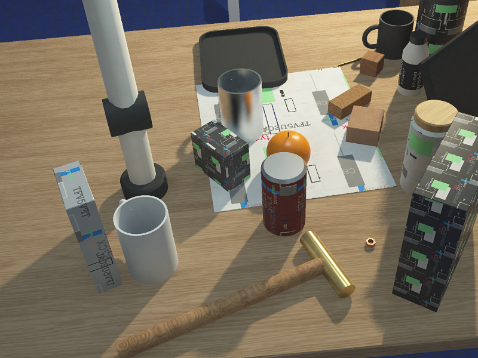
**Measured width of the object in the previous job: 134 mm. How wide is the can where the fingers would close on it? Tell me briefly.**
63 mm or so.

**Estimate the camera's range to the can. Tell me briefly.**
Depth: 834 mm.

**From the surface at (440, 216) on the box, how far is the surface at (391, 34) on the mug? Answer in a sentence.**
The distance is about 620 mm.

